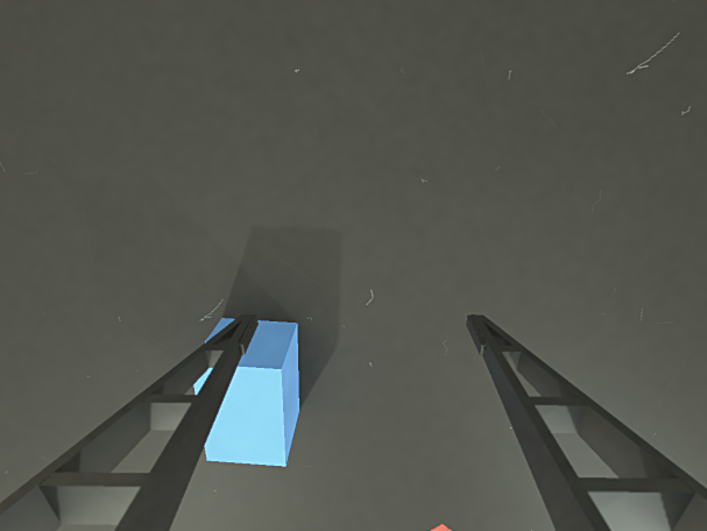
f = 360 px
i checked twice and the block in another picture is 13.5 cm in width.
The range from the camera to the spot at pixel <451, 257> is 23.4 cm.
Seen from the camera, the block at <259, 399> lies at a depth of 22.5 cm.
